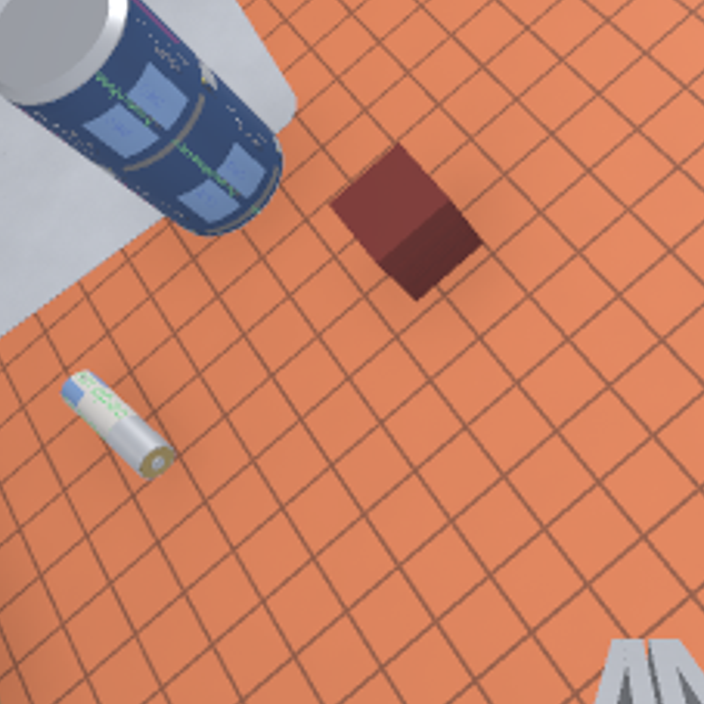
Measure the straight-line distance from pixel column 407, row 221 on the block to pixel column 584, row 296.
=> approximately 0.08m
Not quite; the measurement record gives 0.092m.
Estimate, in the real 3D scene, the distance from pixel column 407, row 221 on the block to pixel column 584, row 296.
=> 0.092m
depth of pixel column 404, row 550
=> approximately 0.459m
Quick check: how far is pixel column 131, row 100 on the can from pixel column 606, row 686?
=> approximately 0.422m
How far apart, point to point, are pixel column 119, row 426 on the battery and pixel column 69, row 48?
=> approximately 0.188m
